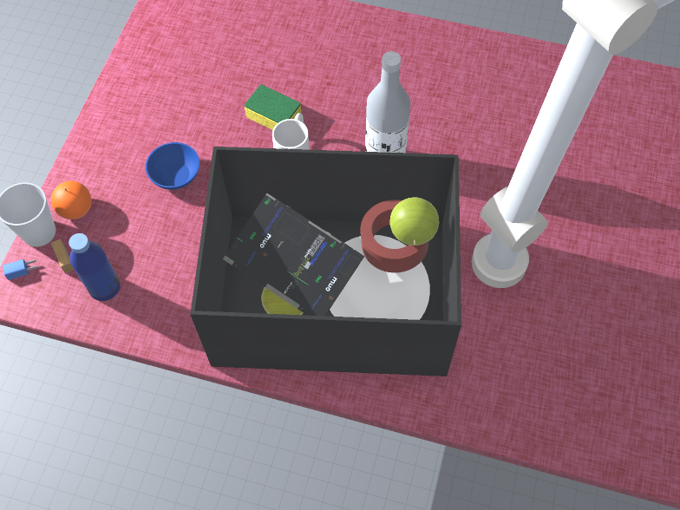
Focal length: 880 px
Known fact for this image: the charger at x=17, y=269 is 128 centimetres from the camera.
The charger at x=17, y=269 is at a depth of 128 centimetres.
